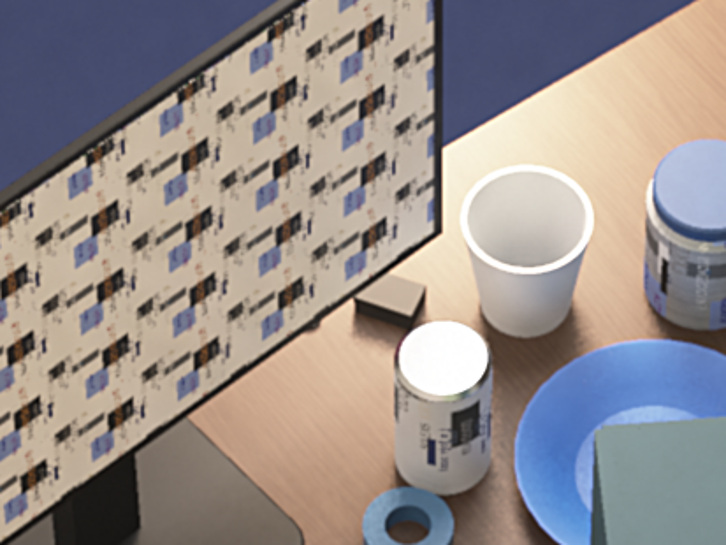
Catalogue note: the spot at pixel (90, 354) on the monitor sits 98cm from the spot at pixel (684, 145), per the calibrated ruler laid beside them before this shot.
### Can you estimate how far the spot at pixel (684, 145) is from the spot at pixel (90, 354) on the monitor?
98cm

